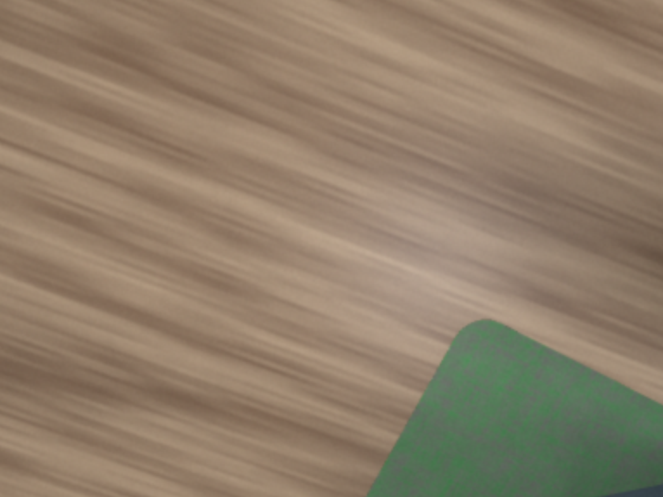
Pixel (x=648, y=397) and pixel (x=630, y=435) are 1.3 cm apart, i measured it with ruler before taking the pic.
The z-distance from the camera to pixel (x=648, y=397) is 16.8 cm.
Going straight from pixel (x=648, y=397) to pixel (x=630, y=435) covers 1.3 cm.
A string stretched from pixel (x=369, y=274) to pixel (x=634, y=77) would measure 9.1 cm.
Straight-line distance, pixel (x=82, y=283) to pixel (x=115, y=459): 5.6 cm.
